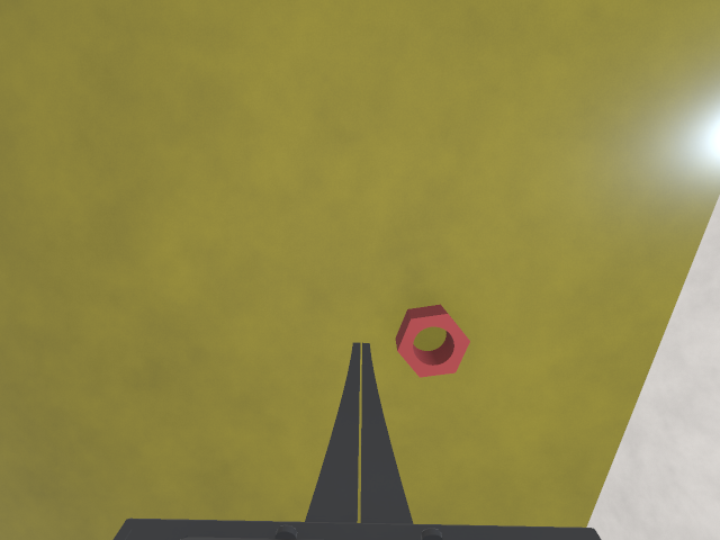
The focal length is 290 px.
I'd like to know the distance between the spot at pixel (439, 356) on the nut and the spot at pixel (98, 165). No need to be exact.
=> 10 inches.
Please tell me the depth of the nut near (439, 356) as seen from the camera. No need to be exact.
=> 7 inches.
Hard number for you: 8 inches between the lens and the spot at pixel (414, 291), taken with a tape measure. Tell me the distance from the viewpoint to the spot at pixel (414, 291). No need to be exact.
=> 8 inches.
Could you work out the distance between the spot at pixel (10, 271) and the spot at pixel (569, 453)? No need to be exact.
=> 17 inches.
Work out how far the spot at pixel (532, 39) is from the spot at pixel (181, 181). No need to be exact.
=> 9 inches.
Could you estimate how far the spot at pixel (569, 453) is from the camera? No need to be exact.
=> 9 inches.
